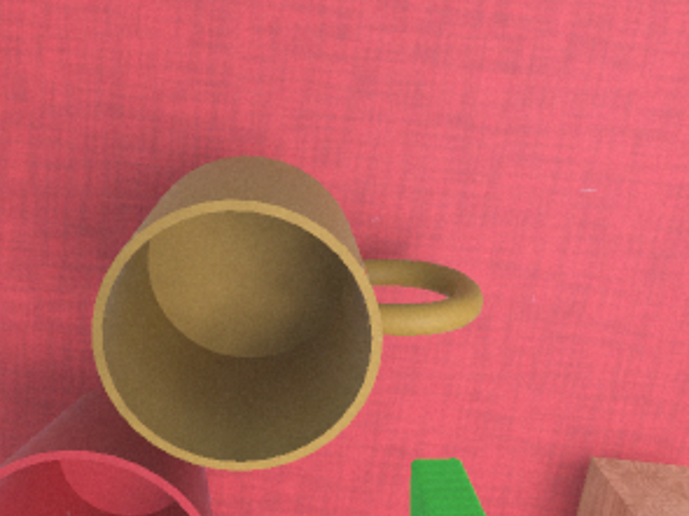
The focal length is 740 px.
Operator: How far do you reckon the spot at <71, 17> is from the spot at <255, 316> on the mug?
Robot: approx 13.2 cm
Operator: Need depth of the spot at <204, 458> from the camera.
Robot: The camera is 22.3 cm from the spot at <204, 458>.
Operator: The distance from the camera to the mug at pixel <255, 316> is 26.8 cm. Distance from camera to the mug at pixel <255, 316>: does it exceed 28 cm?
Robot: No
